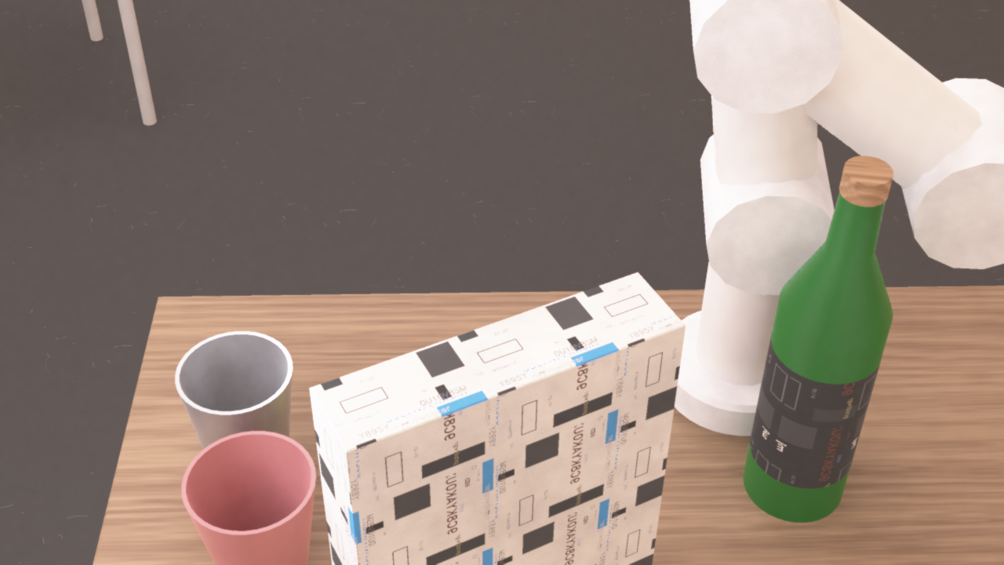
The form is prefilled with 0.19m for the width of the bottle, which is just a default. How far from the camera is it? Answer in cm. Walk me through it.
Actual span ~ 7.4 cm
Edges: (774, 323), (882, 353)
Span in pixels = sqrt((882 - 774)**2 + (353 - 323)**2) = 112 px
Focal length ~ 1310 px
Depth = focal length * actual span / span in pixels = 1310 * 7.4 / 112 = 86.6 cm
